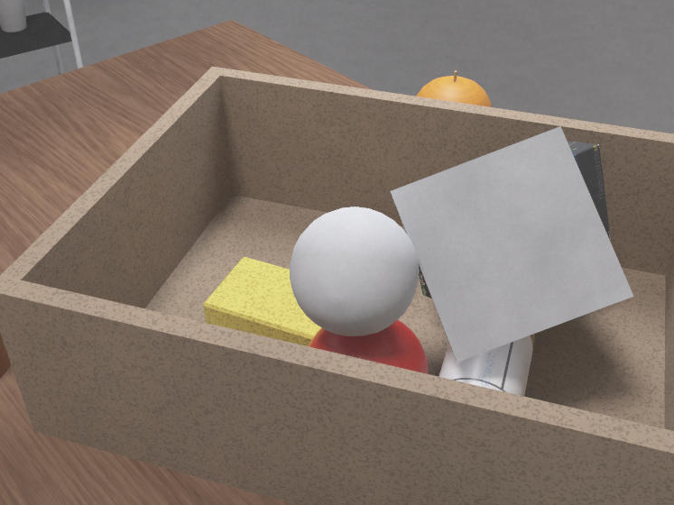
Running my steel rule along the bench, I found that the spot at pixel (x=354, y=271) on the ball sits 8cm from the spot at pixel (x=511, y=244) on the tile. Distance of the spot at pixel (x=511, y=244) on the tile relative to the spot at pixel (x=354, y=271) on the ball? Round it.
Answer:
8cm
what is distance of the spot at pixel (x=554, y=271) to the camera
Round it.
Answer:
37cm
